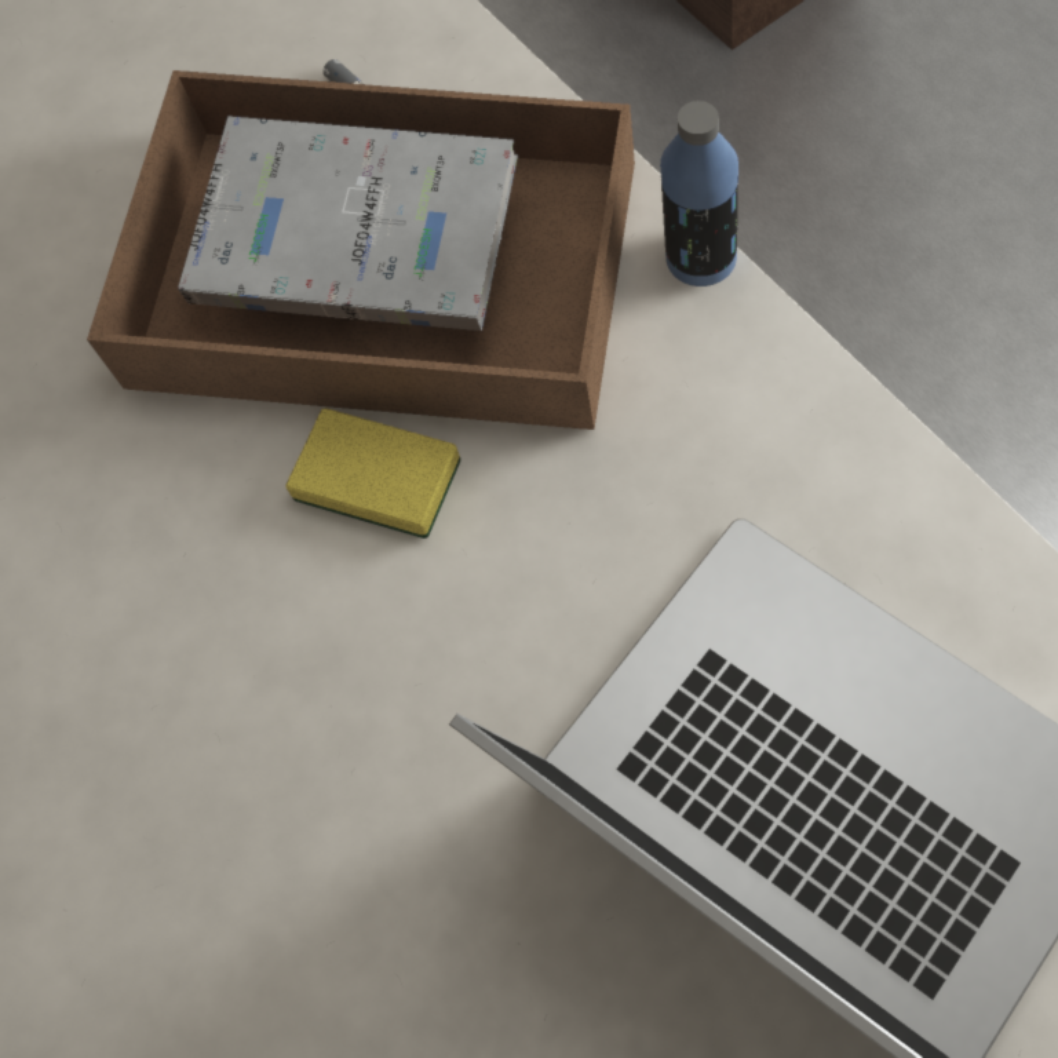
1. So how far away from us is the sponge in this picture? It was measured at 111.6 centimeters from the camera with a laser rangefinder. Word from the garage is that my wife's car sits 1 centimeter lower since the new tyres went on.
111.6 centimeters.
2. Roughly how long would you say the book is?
24.1 centimeters.
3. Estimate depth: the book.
115.3 centimeters.
